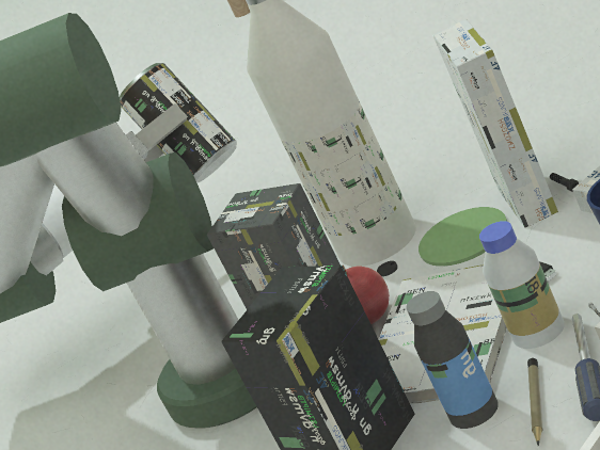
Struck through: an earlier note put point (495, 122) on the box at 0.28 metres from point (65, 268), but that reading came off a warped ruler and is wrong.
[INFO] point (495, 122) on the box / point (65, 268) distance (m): 0.64
